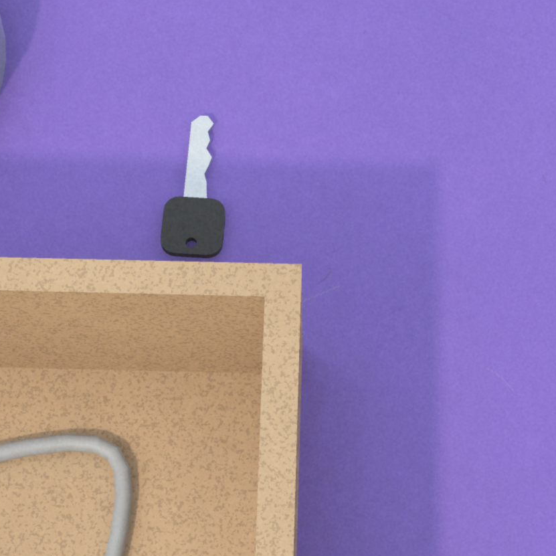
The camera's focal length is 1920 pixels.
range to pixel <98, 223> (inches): 27.6
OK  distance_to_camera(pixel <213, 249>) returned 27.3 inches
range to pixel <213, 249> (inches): 27.3
